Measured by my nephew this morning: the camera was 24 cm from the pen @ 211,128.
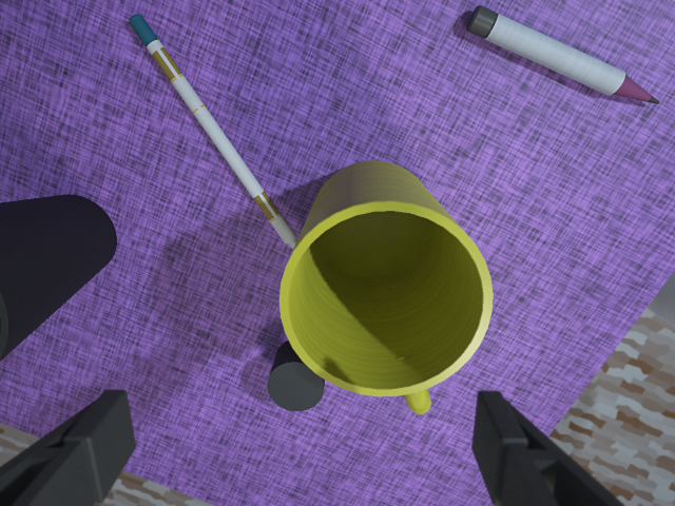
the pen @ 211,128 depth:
24 cm
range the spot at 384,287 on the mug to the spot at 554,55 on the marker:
14 cm
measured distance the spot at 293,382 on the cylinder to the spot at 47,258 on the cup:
14 cm
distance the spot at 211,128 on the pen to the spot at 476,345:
17 cm
